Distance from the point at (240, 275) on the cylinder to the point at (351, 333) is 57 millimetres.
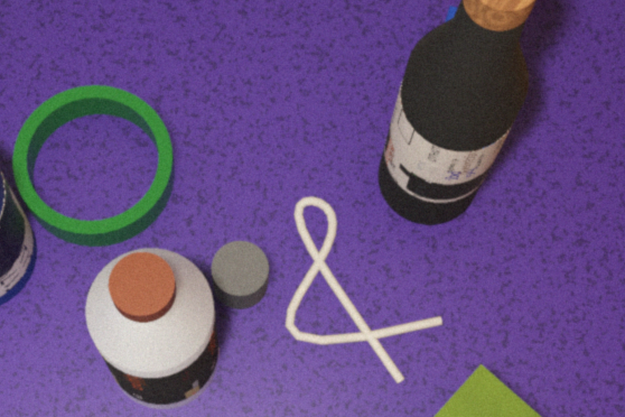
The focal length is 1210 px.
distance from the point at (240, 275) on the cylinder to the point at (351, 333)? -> 57 millimetres
